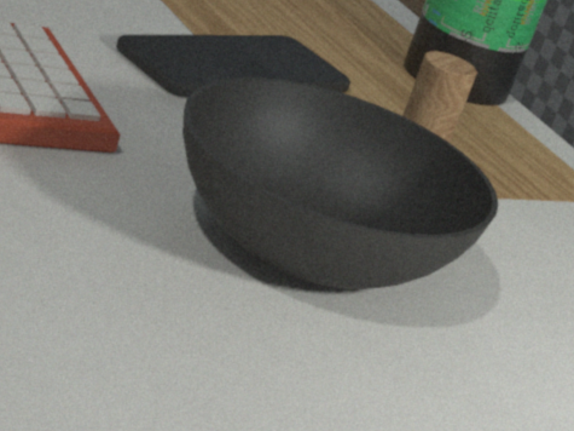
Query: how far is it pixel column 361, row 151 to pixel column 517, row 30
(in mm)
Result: approx 245 mm
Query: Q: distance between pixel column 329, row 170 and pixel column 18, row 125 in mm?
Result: ~166 mm
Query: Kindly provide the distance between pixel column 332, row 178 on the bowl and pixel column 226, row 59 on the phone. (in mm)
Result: 162 mm
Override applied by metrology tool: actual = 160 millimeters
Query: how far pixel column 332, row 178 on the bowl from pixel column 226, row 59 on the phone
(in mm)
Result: The stated value is 160 mm.
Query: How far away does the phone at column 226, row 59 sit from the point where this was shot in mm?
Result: The camera is 944 mm from the phone at column 226, row 59.
